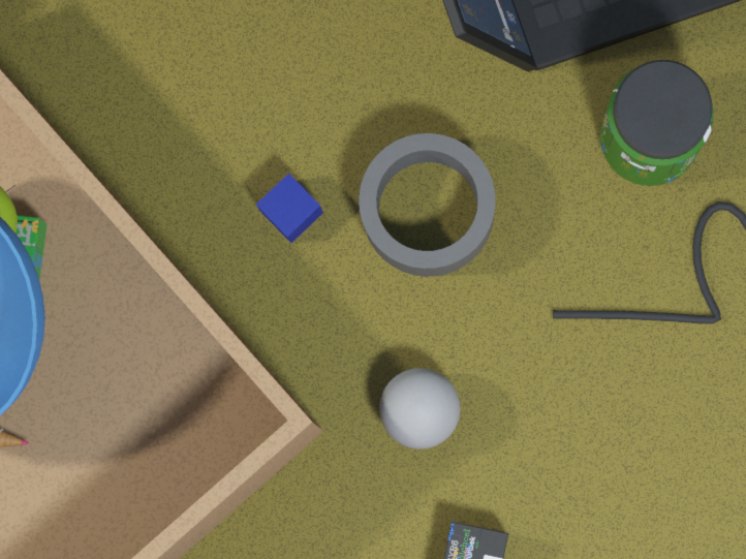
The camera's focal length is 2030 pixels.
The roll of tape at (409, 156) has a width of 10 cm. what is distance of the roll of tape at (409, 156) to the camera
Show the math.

Real size ≈ 10.0 cm, as given
Edge pixels: (360, 205), (494, 205)
Size in the image = 494 - 360 = 134 px
Distance from the camera = focal length * real size / size in the image = 2030 * 10.0 / 134 = 151.5 cm
